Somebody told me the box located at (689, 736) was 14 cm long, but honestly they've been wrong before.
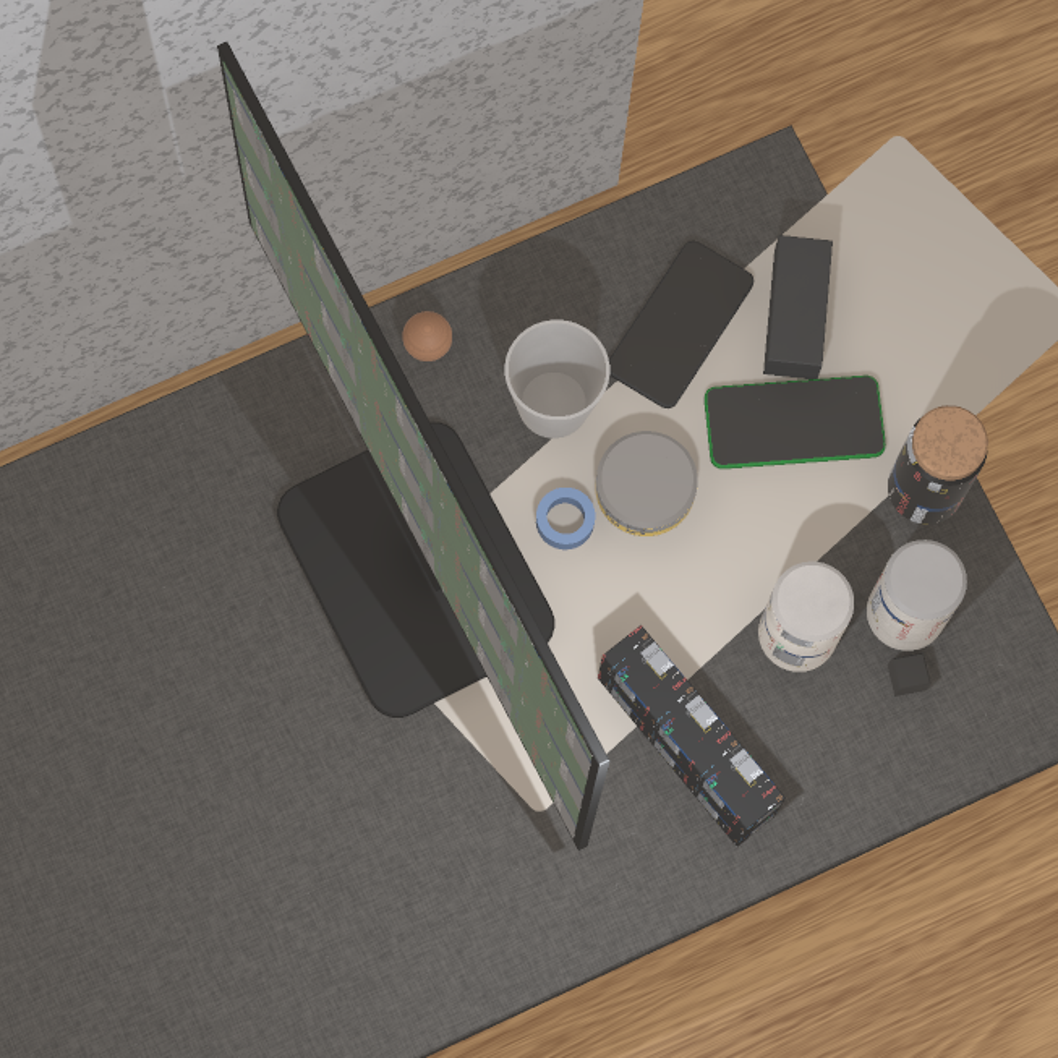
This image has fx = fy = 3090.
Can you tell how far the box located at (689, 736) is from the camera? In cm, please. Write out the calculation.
Actual span ~ 18.6 cm
Opposite edges: (614, 645), (763, 825)
Apparent span = sqrt((763 - 614)**2 + (825 - 645)**2) = 234 px
Depth = focal length * actual span / apparent span = 3090 * 18.6 / 234 = 245.6 cm
